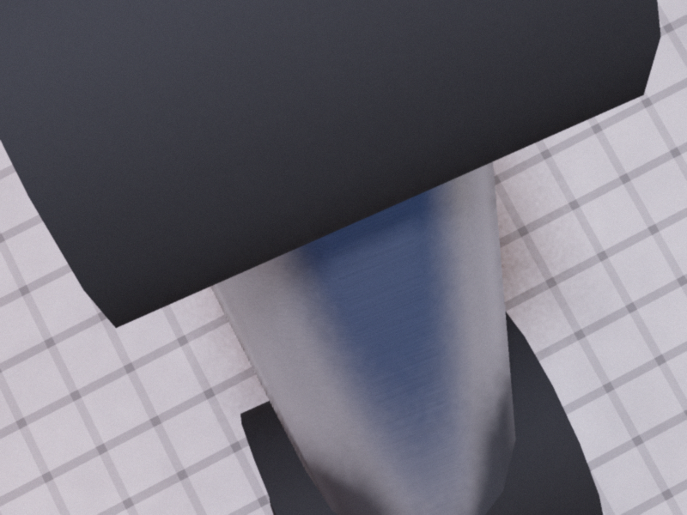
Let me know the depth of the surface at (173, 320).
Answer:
58.7 cm
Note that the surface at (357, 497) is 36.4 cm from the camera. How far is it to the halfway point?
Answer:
18.2 cm
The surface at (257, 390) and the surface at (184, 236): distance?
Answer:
39.6 cm
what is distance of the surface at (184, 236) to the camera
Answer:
19.2 cm
